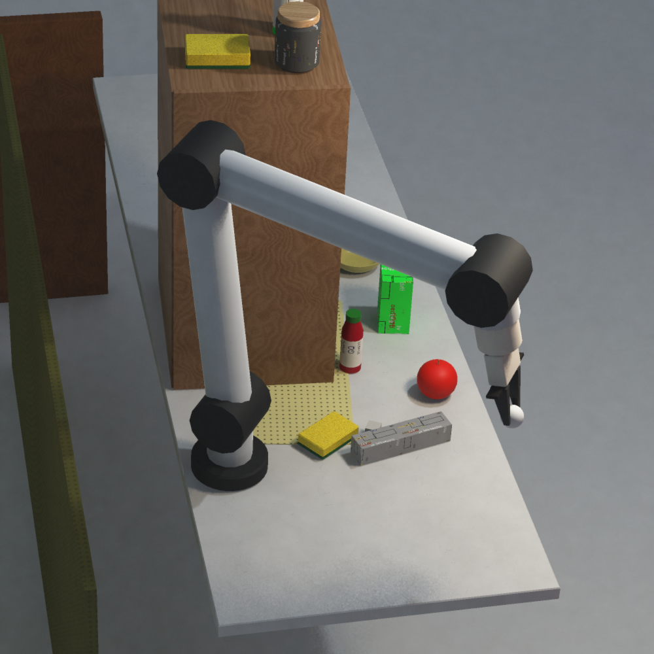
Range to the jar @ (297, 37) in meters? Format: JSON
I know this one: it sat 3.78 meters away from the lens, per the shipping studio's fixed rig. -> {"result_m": 3.78}
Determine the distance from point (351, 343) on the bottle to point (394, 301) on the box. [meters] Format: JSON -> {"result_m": 0.16}
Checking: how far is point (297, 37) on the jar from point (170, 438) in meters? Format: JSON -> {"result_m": 1.78}
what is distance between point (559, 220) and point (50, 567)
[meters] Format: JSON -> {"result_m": 2.24}
